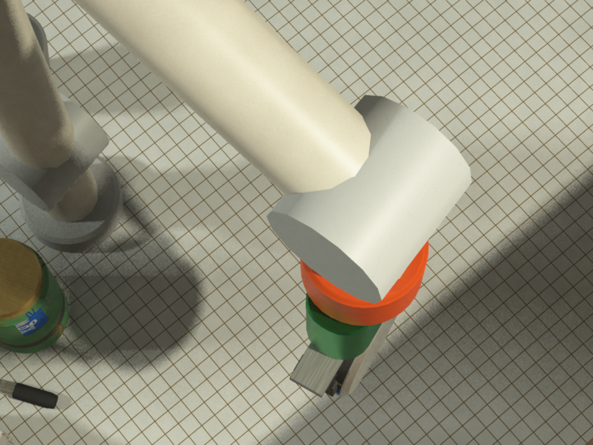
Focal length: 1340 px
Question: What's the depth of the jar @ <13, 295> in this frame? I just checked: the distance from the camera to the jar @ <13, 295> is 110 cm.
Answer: 110 cm.

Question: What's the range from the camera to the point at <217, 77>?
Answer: 61.9 cm.

